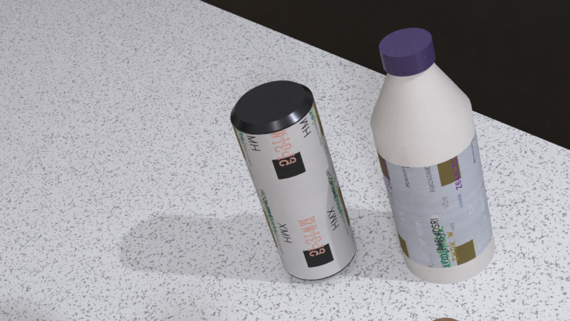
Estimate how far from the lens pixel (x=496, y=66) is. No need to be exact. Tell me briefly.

Maybe 84 cm.

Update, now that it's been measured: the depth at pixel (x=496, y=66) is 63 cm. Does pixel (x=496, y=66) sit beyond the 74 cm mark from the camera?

No

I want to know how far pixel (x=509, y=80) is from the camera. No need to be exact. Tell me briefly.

Depth: 63 cm.

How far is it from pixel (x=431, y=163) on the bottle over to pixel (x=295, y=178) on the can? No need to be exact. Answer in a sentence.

It comes to 6 cm.

